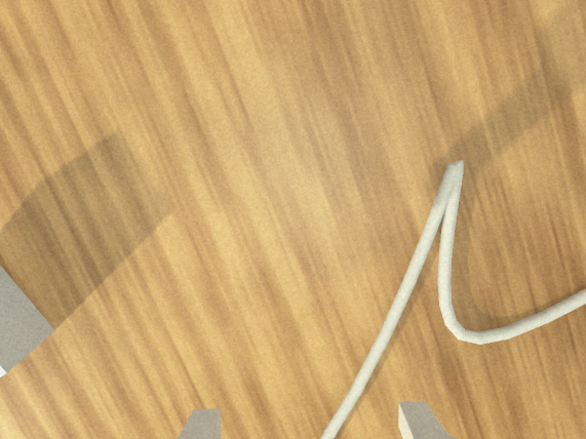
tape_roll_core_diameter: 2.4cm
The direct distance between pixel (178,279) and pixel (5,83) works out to 10.1cm.
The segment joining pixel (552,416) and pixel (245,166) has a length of 18.4cm.
